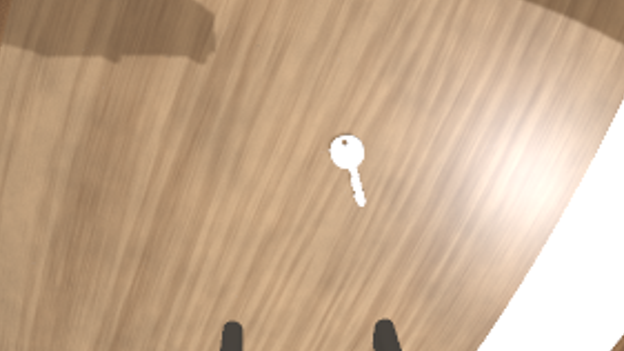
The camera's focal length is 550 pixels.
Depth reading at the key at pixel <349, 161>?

37.2 cm

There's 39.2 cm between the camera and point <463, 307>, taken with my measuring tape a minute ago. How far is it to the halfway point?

19.6 cm

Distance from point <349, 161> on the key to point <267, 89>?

7.4 cm

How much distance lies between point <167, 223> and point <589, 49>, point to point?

33 cm

